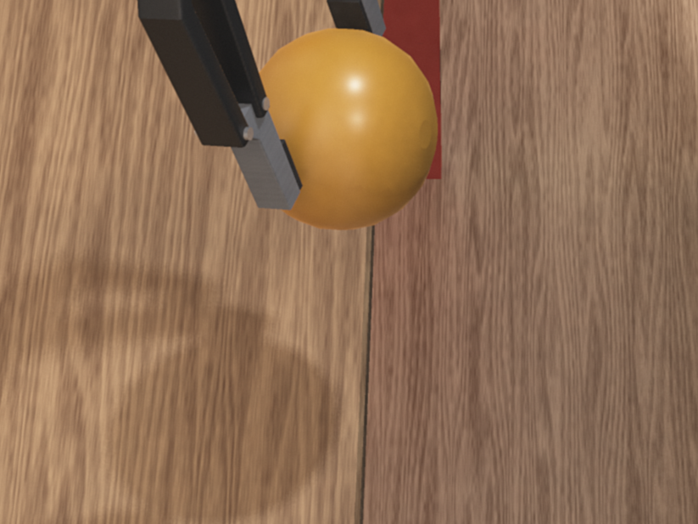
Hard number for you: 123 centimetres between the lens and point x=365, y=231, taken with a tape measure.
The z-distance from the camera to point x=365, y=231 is 123 centimetres.
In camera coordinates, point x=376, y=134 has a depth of 104 centimetres.
